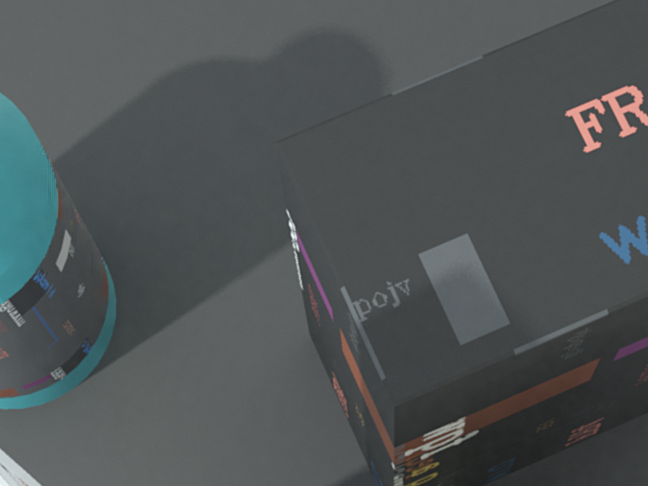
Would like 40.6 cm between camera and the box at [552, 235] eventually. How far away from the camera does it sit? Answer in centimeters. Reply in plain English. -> The distance from the camera to the box at [552, 235] is 36.7 cm.
